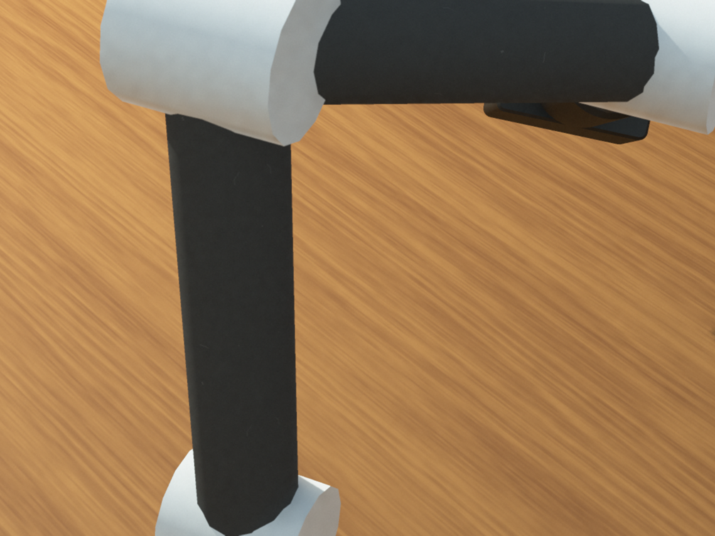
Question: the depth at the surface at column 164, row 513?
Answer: Around 30 inches.

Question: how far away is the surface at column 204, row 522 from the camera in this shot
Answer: Around 30 inches.

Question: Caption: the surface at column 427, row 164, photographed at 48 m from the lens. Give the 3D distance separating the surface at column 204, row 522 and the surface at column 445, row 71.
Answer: Around 10 inches.

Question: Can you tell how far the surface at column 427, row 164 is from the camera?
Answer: That 48 m doesn't fit this picture. I'd estimate 48 inches.

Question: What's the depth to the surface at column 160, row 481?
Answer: Around 38 inches.

